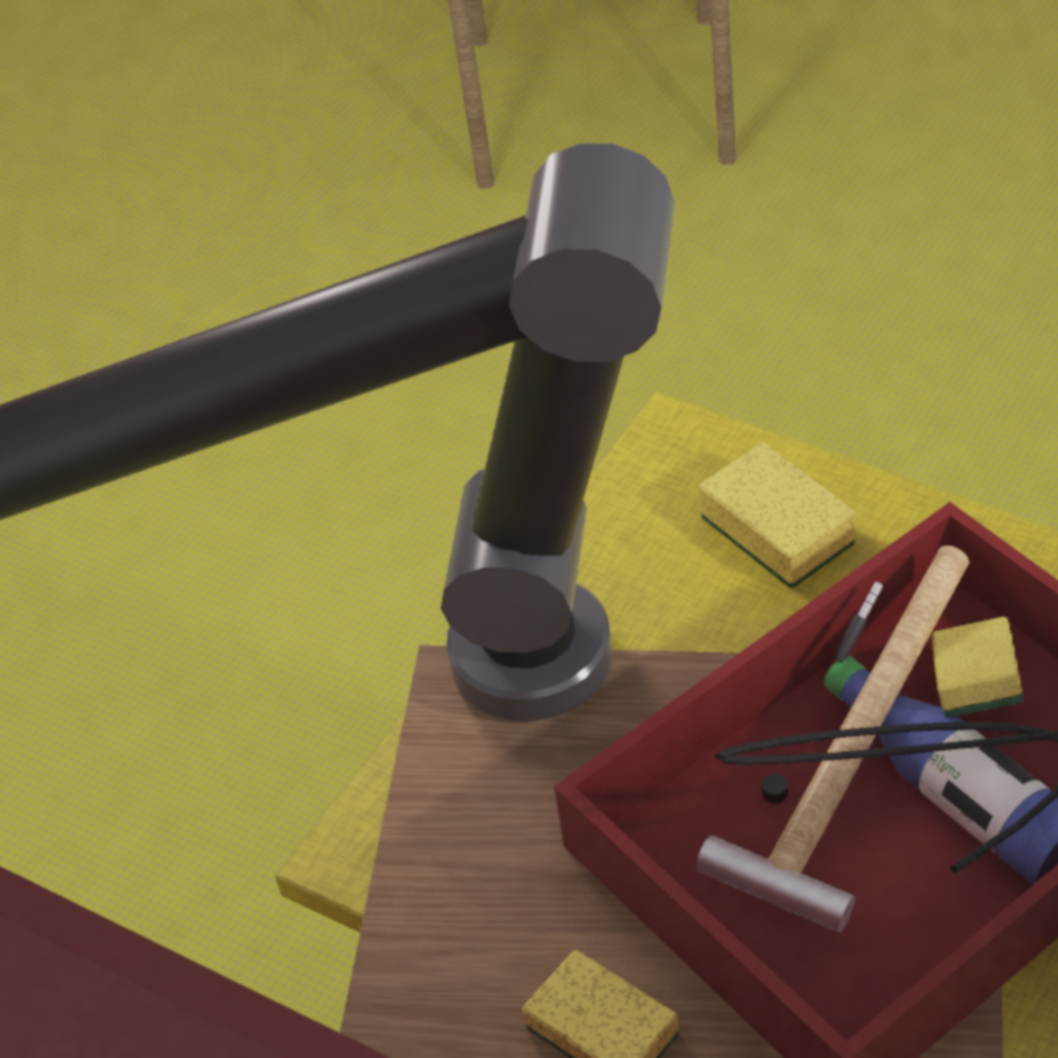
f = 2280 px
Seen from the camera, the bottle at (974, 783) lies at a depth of 1.62 m.
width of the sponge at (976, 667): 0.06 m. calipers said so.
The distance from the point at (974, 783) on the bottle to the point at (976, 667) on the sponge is 0.09 m.
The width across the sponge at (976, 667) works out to 0.06 m.
